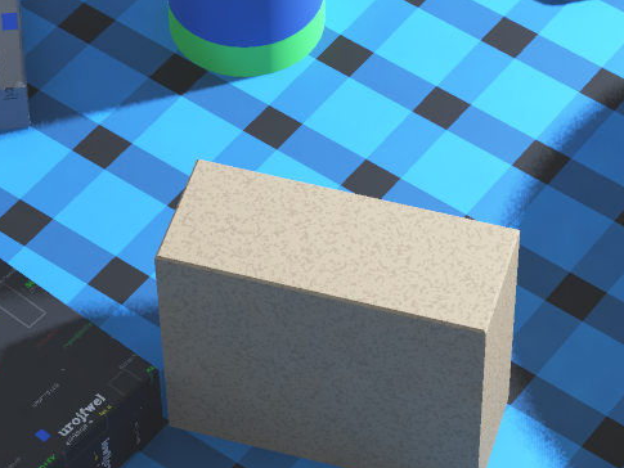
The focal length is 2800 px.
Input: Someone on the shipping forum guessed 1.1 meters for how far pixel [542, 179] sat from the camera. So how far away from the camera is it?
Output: About 0.94 meters from the camera.
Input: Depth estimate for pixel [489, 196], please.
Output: Around 0.93 meters.
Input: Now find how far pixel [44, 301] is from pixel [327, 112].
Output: Close to 0.14 meters.
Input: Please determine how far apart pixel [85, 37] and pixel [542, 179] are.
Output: roughly 0.17 meters
